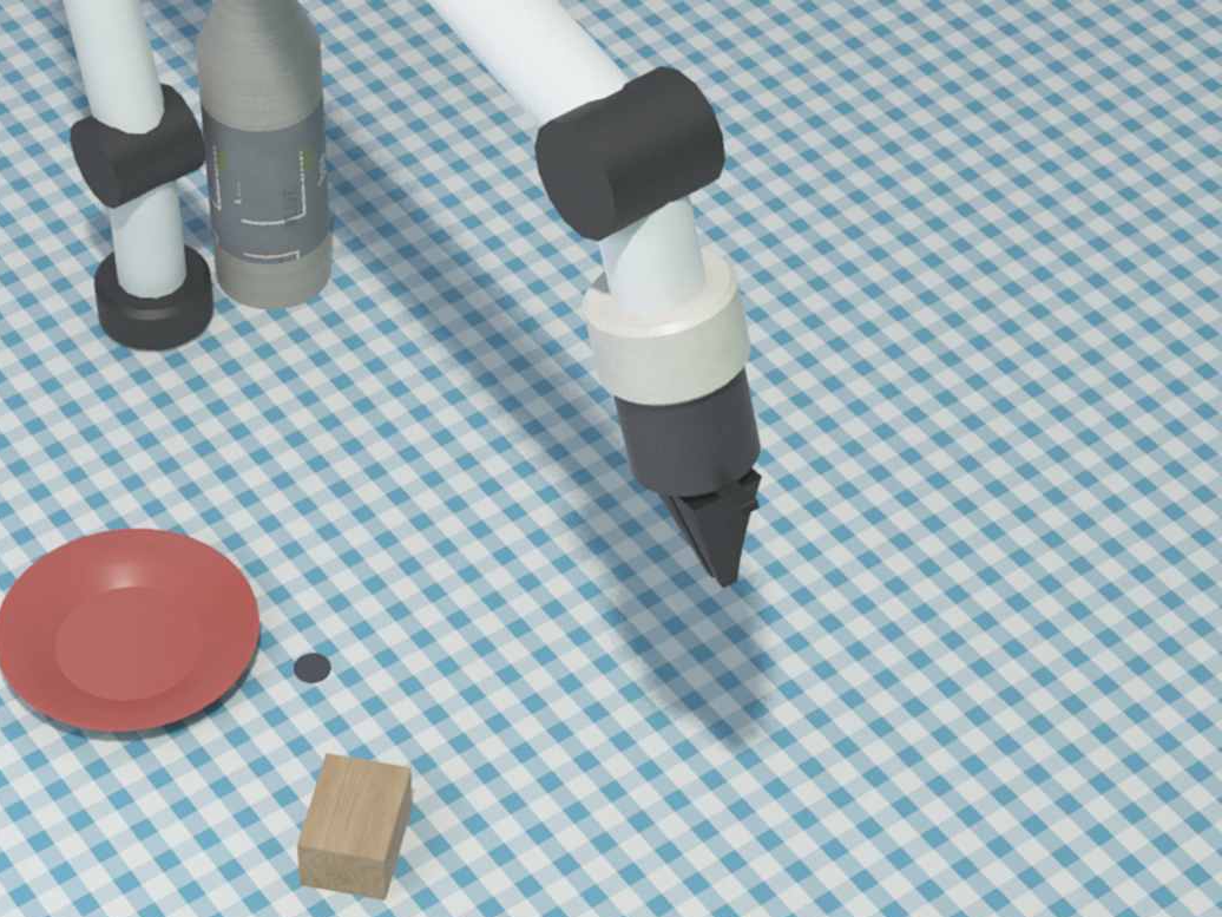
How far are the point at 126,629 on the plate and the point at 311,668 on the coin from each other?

0.11 m

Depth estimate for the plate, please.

1.71 m

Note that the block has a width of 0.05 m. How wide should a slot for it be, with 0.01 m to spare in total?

0.06 m

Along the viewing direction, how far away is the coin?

1.56 m

